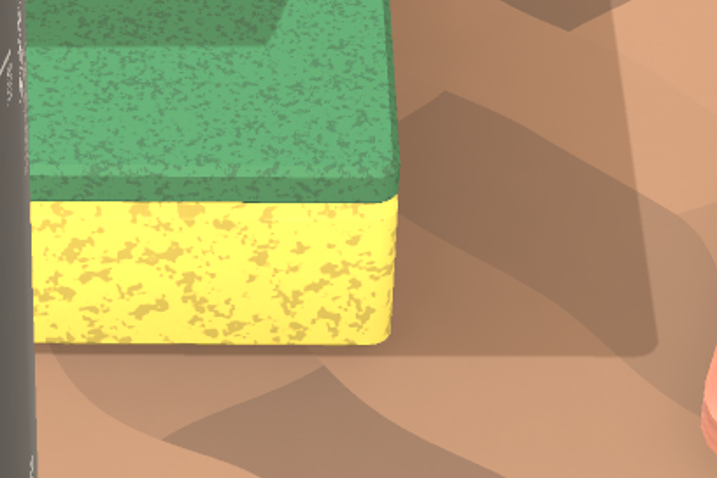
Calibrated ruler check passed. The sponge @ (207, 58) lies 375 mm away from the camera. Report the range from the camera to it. The stated value is 375 mm.
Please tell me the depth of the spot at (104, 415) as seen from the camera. 370 mm.
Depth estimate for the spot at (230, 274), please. The depth is 370 mm.
